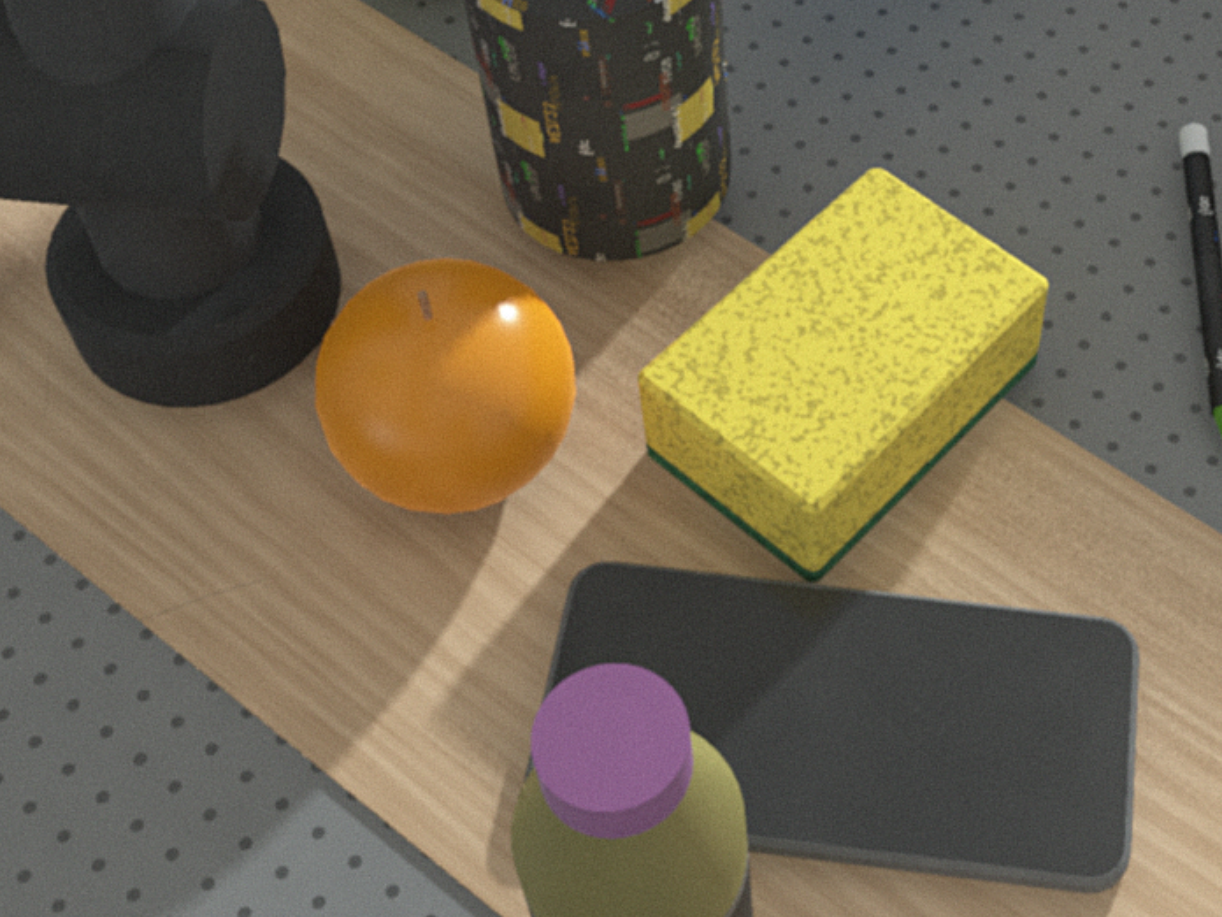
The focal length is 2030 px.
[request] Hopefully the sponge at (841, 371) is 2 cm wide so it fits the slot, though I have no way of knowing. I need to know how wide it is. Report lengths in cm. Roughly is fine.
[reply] 7 cm
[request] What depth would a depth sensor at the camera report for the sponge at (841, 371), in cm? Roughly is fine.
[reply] 56 cm
